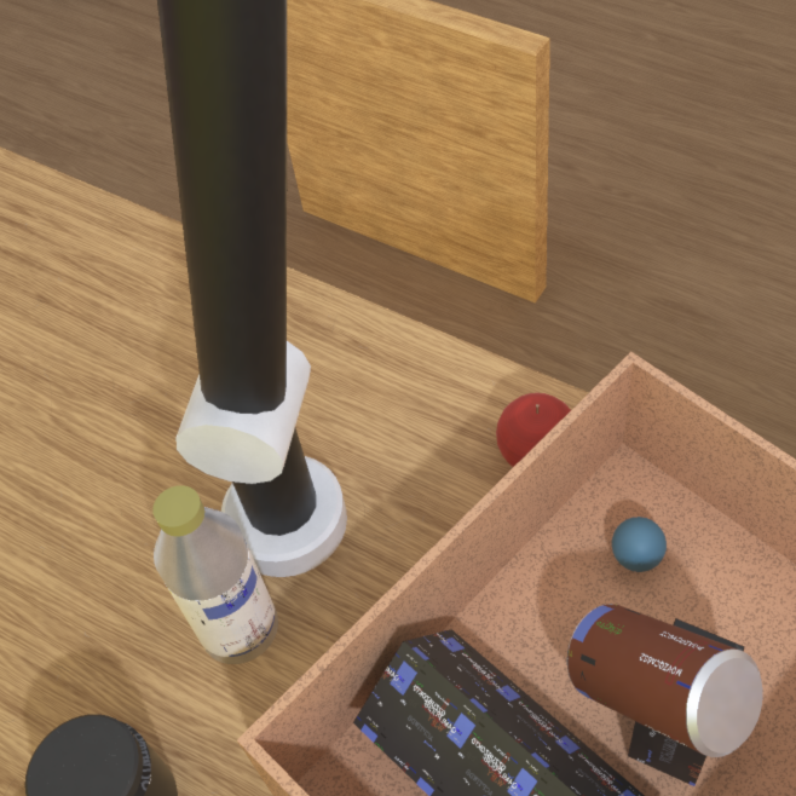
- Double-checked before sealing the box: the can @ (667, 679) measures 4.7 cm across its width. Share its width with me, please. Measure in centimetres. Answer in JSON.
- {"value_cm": 4.7}
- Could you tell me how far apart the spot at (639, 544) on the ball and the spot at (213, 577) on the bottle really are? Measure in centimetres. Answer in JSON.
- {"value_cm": 23.5}
